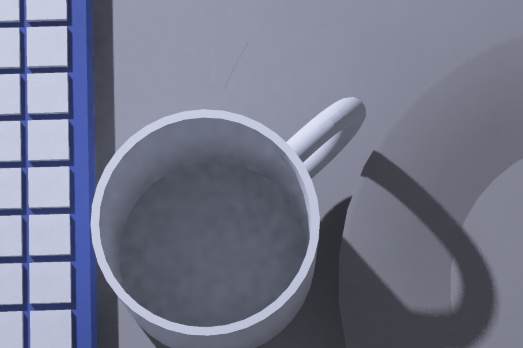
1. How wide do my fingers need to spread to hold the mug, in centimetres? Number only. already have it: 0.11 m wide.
11
